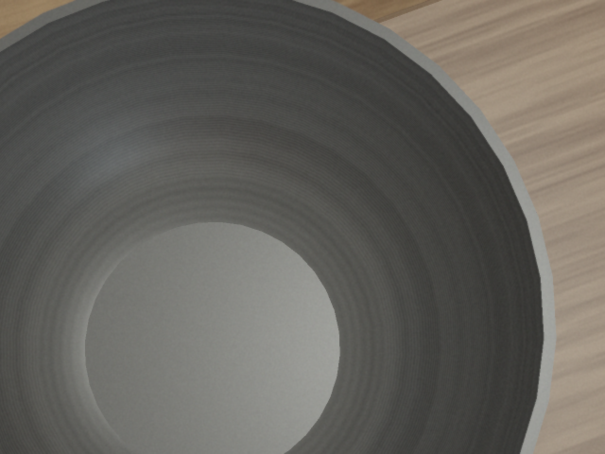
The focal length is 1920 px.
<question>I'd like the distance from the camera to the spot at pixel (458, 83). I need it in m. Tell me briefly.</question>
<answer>0.55 m.</answer>
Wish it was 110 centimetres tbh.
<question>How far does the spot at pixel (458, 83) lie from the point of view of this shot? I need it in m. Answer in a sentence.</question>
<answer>It's 0.55 m away.</answer>
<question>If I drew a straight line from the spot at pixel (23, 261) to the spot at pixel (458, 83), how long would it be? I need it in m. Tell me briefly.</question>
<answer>About 0.133 m.</answer>
